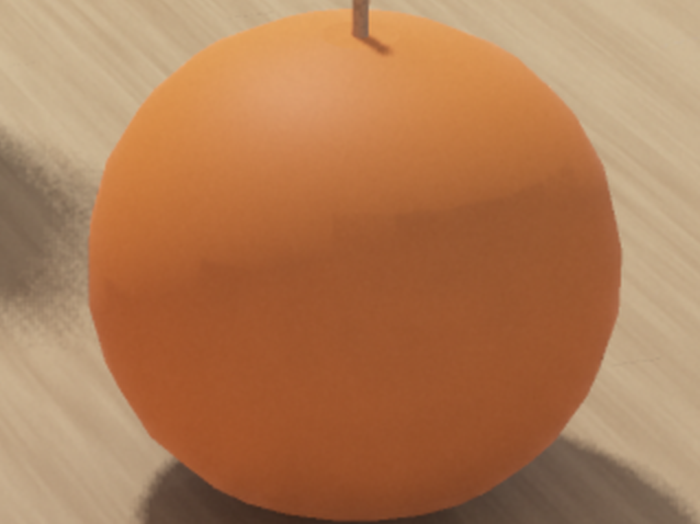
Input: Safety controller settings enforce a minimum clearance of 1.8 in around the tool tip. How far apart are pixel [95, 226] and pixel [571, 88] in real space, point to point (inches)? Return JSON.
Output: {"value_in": 7.7}
